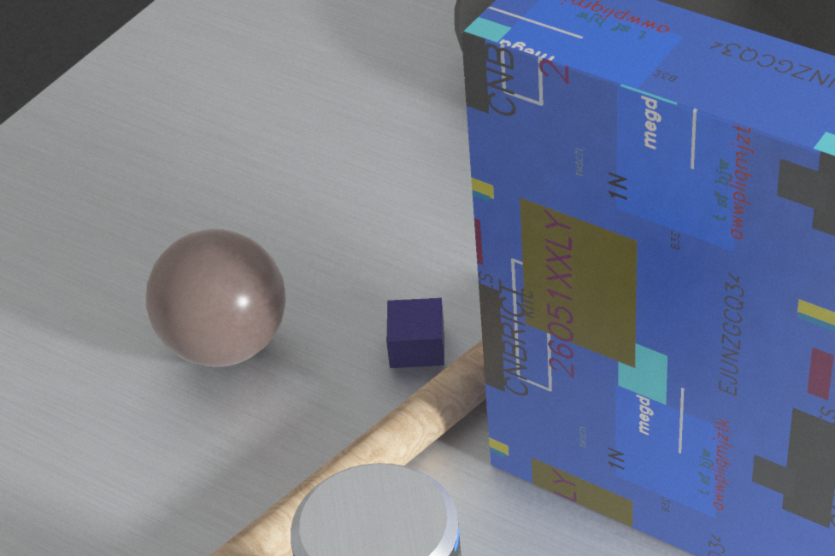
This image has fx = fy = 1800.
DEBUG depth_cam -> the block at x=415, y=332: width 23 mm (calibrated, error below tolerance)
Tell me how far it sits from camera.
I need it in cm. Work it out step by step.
Actual span ≈ 2.3 cm (given)
Edge pixels: (387, 334), (444, 331)
Span in pixels = √((444 - 387)² + (334 - 331)²) = 57 px
Distance from the camera = focal length · actual span / span in pixels = 1800 · 2.3 / 57 = 72.6 cm
